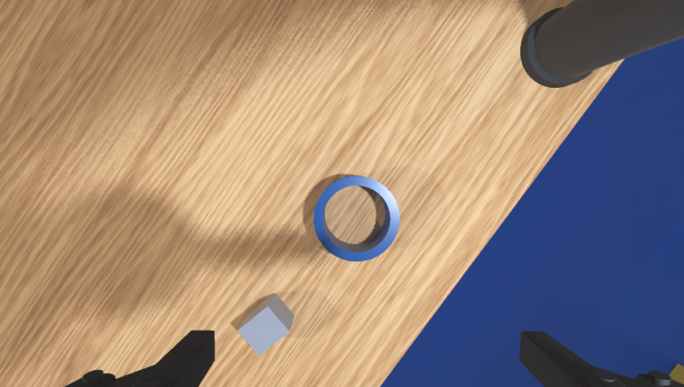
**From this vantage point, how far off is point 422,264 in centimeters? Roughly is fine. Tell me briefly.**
Looks like 46 cm.

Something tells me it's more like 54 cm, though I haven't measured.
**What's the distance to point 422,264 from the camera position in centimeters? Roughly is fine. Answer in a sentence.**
It's roughly 46 cm from the lens.

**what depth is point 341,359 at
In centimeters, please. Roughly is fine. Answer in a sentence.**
The depth is 47 cm.

